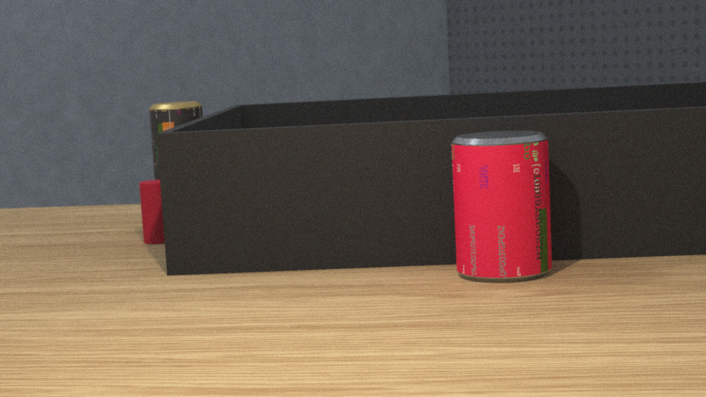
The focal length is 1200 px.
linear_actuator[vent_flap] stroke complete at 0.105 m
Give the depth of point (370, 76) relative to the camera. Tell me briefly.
Somewhere near 5.297 m.

